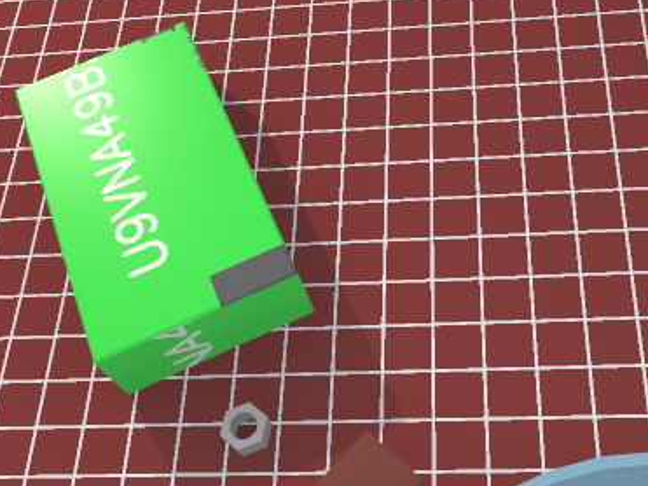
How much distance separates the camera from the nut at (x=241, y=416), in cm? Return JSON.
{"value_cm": 25}

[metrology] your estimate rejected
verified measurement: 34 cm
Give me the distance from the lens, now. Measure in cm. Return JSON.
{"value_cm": 34}

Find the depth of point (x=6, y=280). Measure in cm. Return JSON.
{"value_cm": 40}

